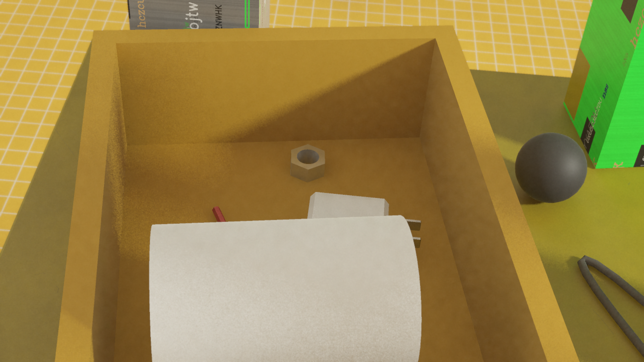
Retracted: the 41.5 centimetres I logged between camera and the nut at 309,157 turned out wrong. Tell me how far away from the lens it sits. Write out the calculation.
Actual span ≈ 1.9 cm
Endpoints: (290, 163), (324, 163)
Span in pixels = 324 − 290 = 34 px
Focal length ≈ 960 px
Distance = focal length × actual span ÷ span in pixels = 960 × 1.9 ÷ 34 = 53.6 cm
